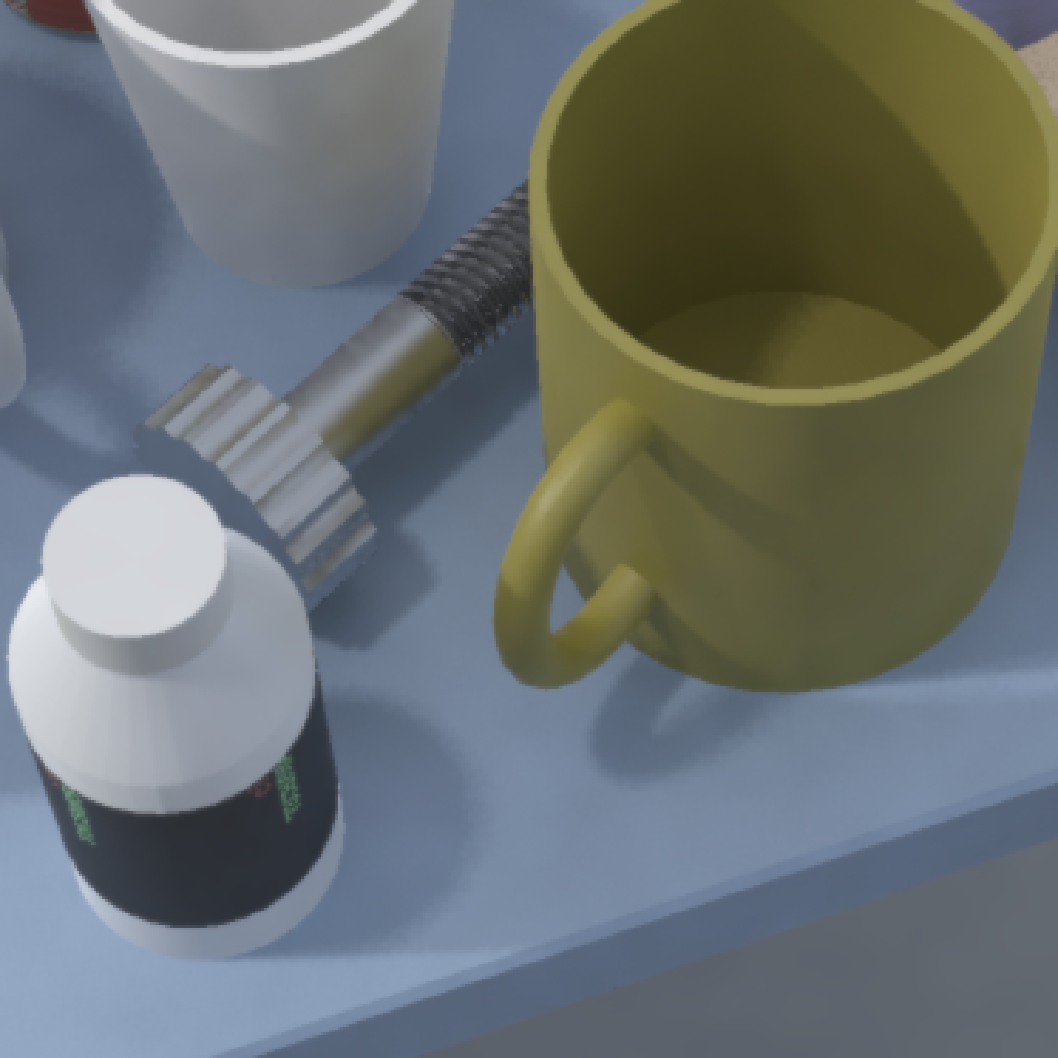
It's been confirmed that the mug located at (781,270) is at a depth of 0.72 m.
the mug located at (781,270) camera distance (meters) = 0.72
